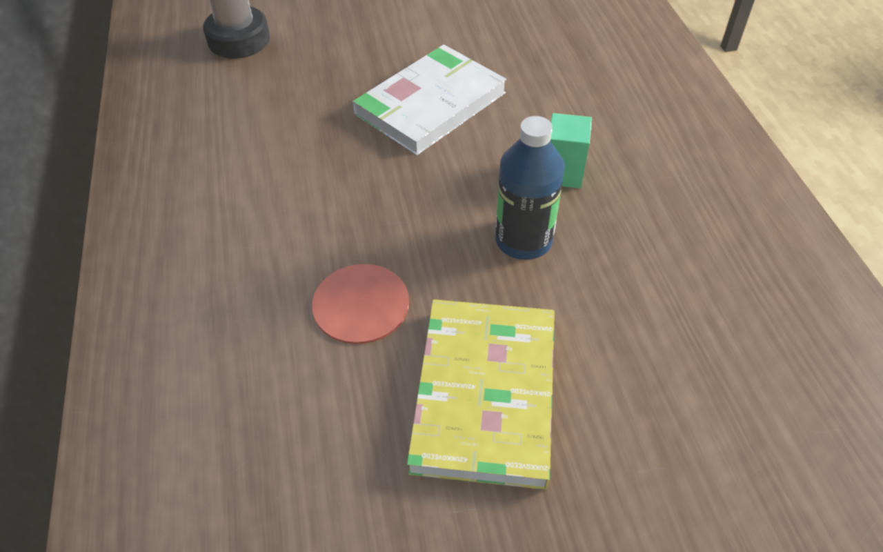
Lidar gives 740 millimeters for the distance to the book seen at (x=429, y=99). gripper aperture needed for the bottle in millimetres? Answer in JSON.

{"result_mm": 48}

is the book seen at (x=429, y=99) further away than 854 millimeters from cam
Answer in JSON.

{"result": false}

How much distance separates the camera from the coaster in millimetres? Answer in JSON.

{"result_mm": 598}

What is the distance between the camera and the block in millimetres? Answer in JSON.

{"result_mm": 644}

